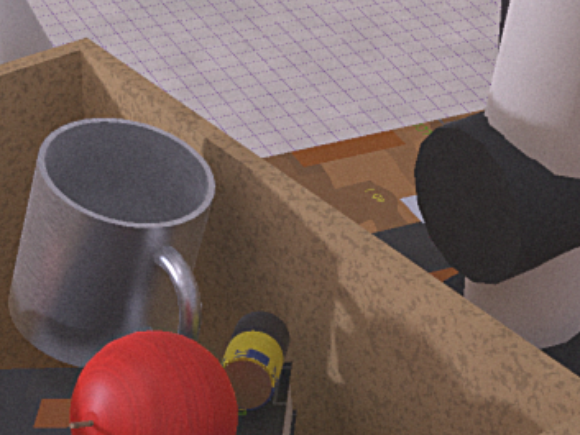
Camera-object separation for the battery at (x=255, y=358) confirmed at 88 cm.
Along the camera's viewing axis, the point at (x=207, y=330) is 102.6 cm out.
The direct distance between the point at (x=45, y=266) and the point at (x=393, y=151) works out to 48.9 cm.
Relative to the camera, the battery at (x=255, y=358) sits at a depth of 88 cm.
